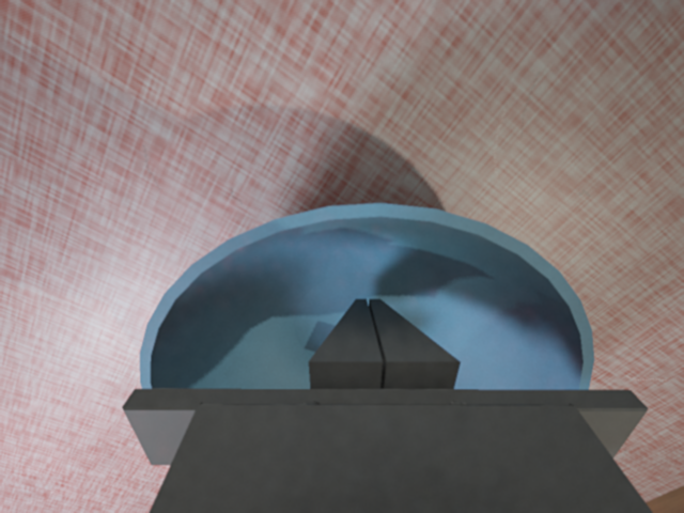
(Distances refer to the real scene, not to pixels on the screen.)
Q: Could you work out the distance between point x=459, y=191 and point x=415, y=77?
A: 0.04 metres
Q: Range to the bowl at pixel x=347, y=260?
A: 0.119 metres
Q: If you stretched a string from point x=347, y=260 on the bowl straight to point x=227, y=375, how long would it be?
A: 0.067 metres
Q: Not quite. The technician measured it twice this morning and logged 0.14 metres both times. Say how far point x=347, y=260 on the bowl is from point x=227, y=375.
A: 0.14 metres
